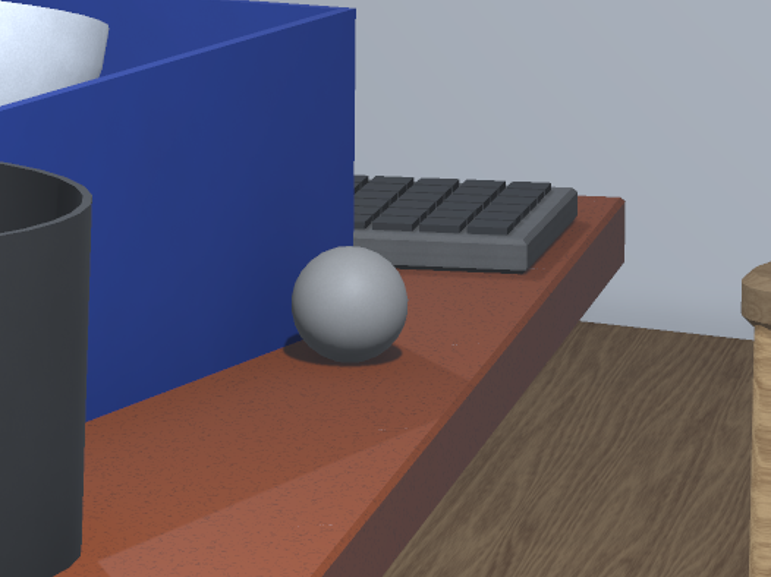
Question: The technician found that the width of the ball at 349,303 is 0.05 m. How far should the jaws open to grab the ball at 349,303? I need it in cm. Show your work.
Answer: Actual span = 5.0 cm (as stated)
Answer: 5.0 cm
